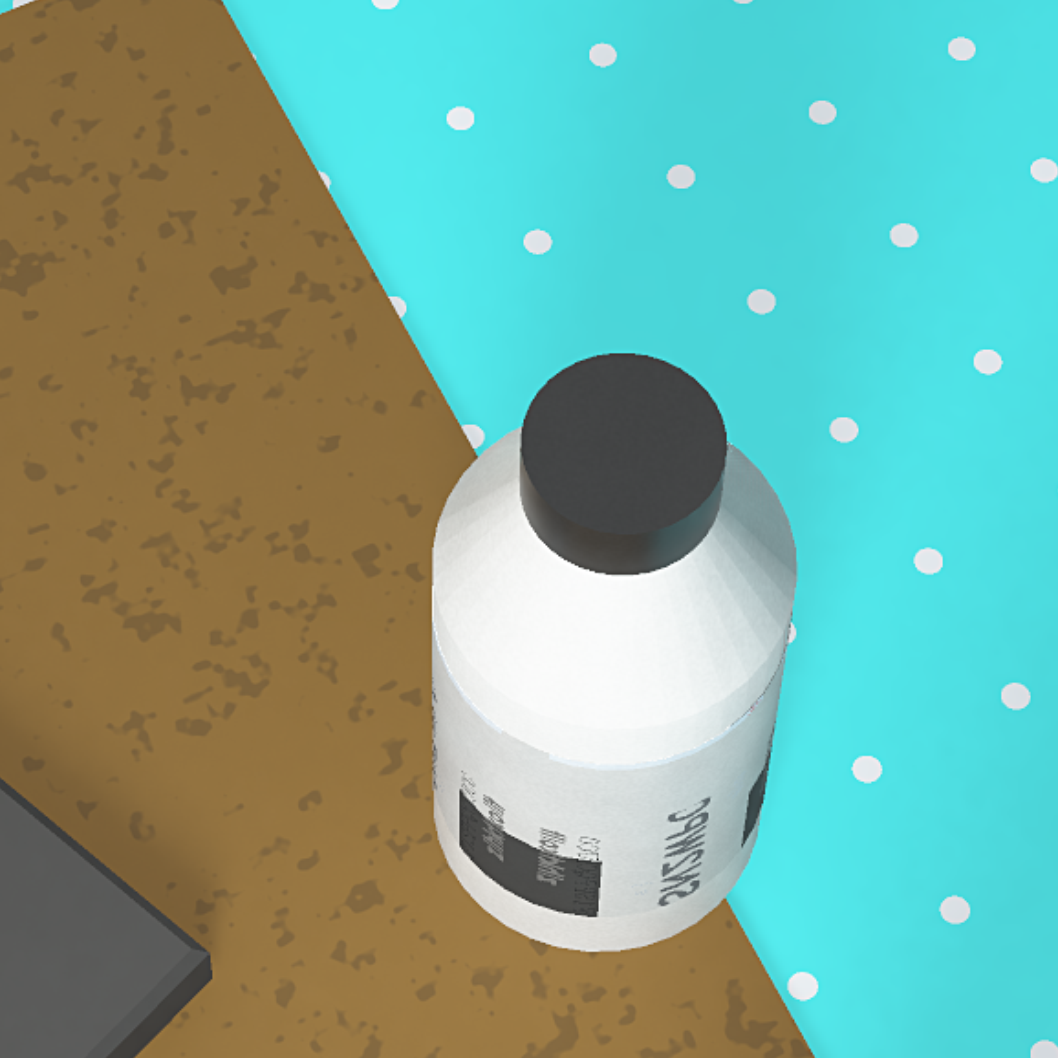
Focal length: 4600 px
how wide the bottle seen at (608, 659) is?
Around 55 mm across.
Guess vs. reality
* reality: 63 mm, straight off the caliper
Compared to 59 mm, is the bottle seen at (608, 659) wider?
yep
